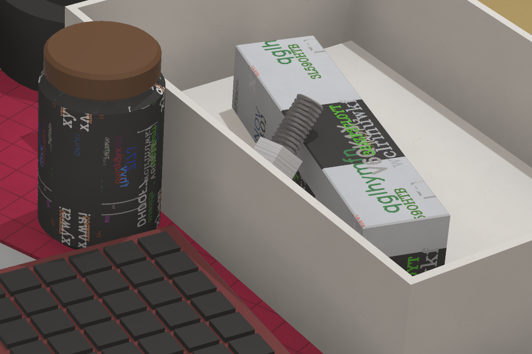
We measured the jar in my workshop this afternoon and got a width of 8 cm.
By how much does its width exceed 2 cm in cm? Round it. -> Going by the figure you gave, it's 6 cm.
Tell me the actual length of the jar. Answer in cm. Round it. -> 14 cm end to end.
